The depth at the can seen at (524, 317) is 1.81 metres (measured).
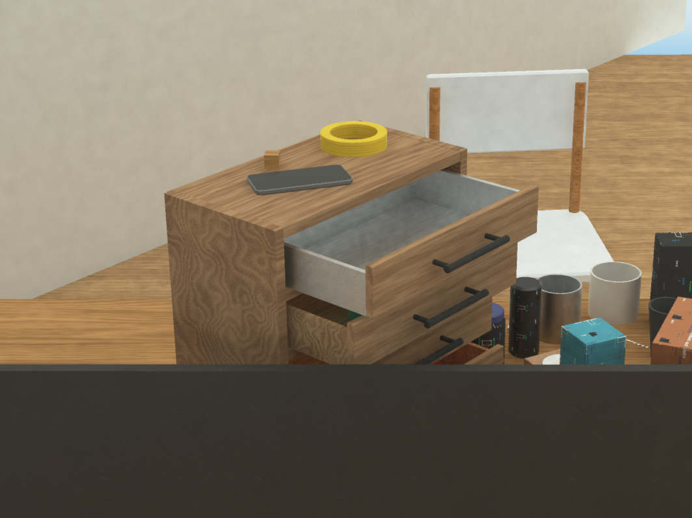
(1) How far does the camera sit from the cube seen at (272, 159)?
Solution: The camera is 1.63 metres from the cube seen at (272, 159).
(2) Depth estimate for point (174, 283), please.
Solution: The depth is 1.6 metres.
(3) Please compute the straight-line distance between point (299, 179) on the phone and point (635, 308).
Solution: 0.58 metres
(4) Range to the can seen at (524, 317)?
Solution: The stated value is 1.81 metres.
